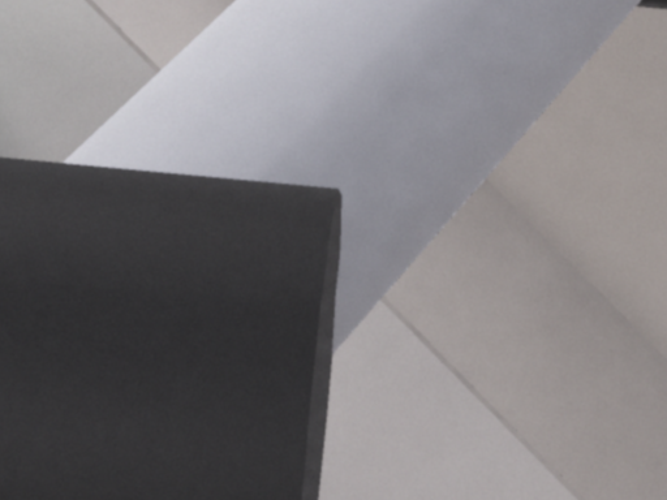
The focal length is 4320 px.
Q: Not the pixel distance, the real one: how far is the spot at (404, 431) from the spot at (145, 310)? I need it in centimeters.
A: About 52 centimetres
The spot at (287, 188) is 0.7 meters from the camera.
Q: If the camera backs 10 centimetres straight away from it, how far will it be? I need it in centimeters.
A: 80 centimetres
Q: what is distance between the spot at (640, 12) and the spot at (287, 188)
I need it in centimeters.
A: About 91.8 centimetres
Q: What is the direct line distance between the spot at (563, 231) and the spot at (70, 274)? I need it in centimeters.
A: About 126.3 centimetres
